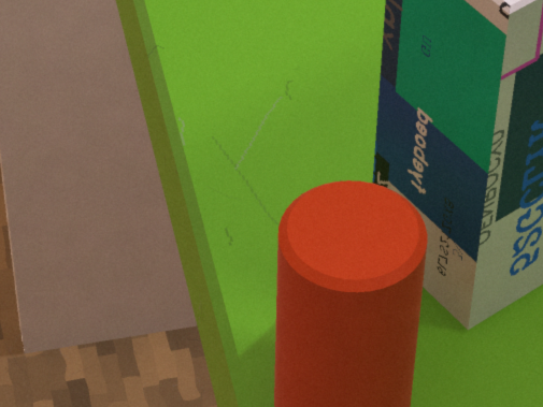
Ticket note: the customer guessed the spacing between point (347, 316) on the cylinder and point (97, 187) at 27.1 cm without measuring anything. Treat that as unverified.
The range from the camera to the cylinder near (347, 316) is 34.1 cm.
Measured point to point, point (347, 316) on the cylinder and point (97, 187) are 84.6 cm apart.
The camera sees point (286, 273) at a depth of 34.3 cm.
